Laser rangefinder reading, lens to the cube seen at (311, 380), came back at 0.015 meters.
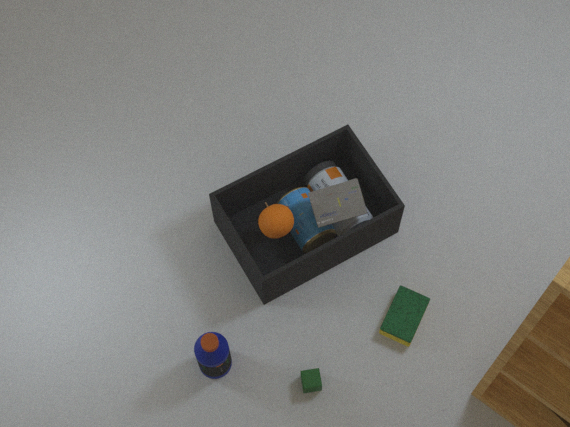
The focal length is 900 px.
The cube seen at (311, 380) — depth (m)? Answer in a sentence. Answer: About 1.59 meters, going by the photo. Is 0.015 meters a typo?
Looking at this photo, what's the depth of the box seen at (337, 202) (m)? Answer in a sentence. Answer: I'd say 1.64 meters.
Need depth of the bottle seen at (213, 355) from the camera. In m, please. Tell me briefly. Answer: Approximately 1.54 meters.
